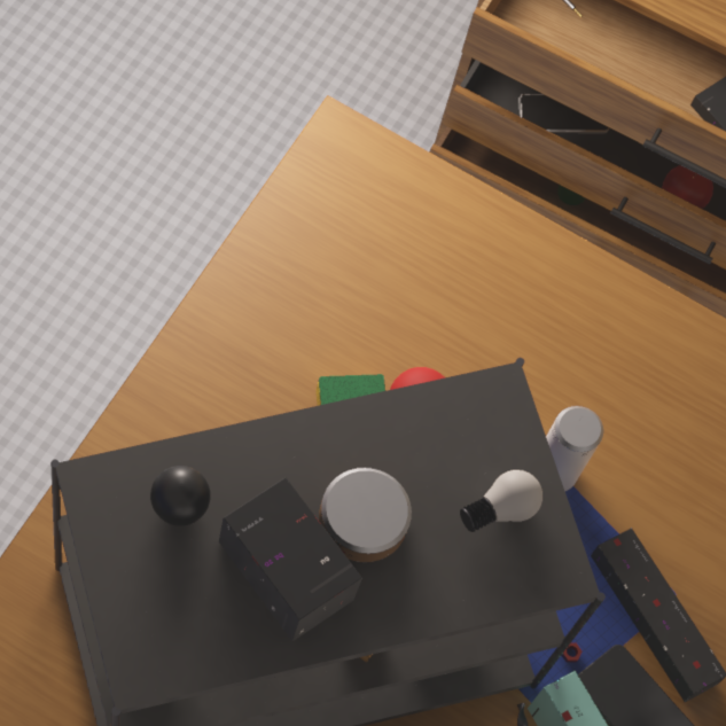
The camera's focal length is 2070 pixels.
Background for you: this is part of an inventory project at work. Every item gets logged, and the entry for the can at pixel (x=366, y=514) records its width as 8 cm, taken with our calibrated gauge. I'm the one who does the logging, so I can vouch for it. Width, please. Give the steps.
Physical size = 8.0 cm, as given
There's nothing to calculate: the width is 8.0 cm.
